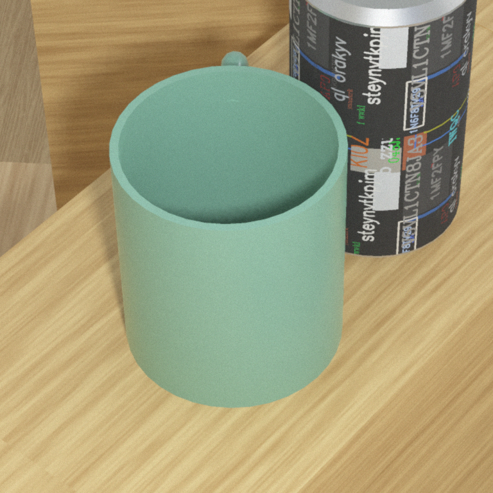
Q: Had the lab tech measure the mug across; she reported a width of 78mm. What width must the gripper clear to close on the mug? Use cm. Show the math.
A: Actual span ≈ 7.8 cm (your figure)
No estimate is needed, so the answer is 7.8 cm.
